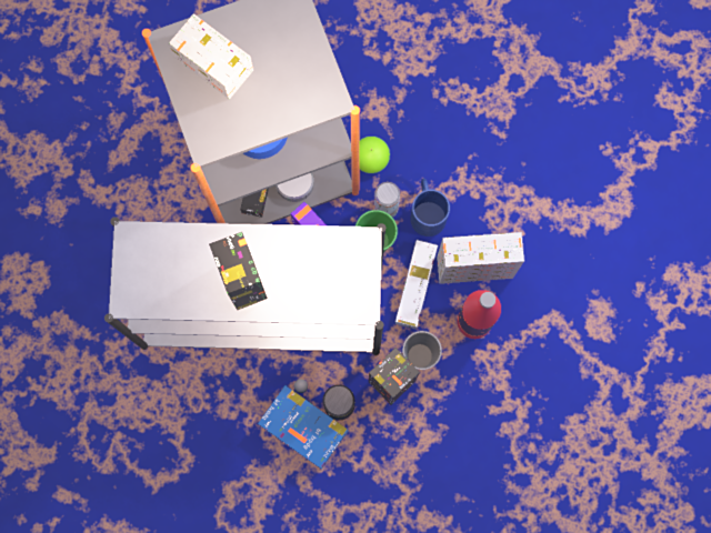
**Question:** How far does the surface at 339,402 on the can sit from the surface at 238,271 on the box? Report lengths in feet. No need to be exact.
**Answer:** 2 ft

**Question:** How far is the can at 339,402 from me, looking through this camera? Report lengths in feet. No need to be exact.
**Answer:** 9 ft

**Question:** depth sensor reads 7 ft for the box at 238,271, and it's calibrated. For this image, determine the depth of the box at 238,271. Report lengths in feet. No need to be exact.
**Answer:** 7 ft

